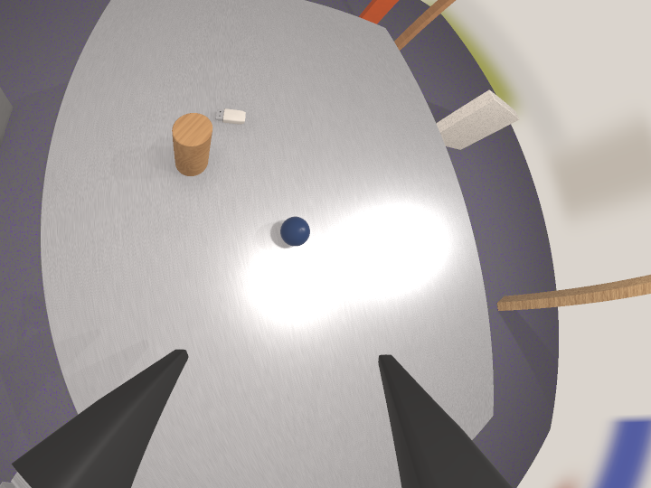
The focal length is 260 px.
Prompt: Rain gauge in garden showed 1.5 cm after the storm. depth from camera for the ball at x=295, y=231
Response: ~31.8 cm

